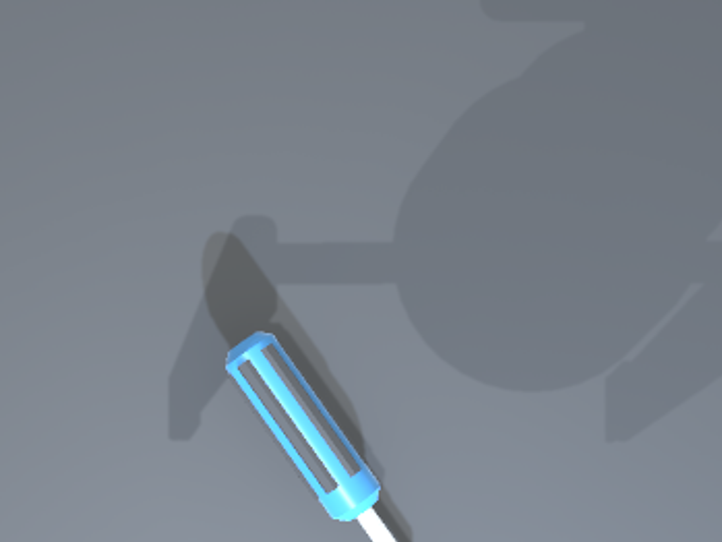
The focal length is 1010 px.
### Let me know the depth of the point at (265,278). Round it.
It's about 29 cm away.

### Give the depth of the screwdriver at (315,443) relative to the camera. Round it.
27 cm or so.

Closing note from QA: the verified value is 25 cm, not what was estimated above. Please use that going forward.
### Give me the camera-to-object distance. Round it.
You said it's 25 cm.

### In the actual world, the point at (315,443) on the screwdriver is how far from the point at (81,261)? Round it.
I get 8 cm.

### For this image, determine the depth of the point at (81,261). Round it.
27 cm from the camera.

